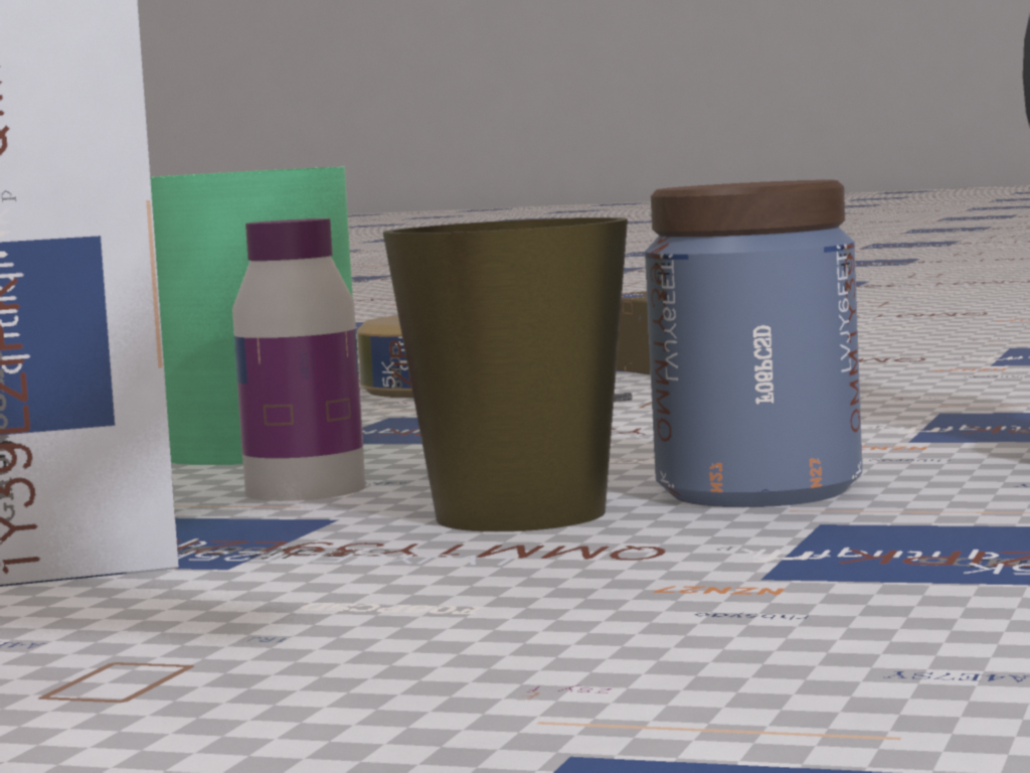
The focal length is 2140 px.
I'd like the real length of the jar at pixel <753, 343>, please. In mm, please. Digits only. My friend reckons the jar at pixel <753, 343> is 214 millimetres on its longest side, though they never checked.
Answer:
102
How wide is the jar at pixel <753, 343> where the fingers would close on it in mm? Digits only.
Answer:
67
